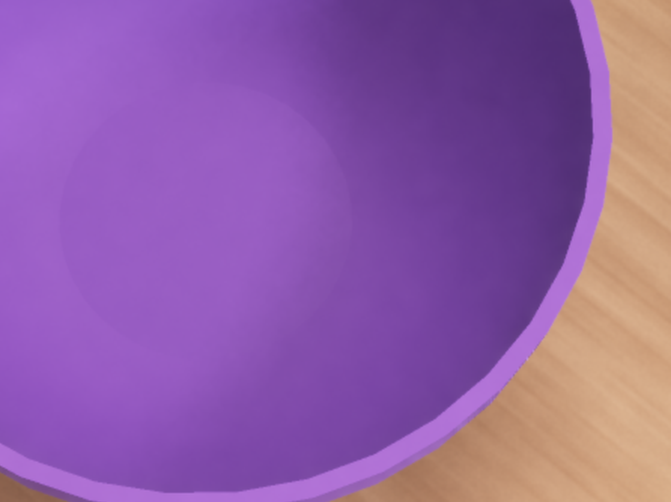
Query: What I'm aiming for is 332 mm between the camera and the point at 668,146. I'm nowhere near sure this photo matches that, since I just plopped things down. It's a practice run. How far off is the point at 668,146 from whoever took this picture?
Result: 582 mm
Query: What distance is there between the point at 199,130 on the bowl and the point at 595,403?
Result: 83 mm
